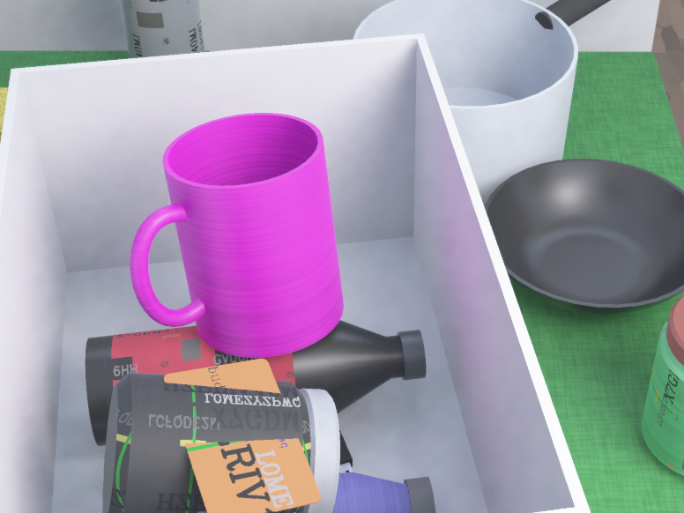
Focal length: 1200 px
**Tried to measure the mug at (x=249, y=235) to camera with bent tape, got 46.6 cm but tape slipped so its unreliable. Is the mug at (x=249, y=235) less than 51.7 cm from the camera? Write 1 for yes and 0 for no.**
0

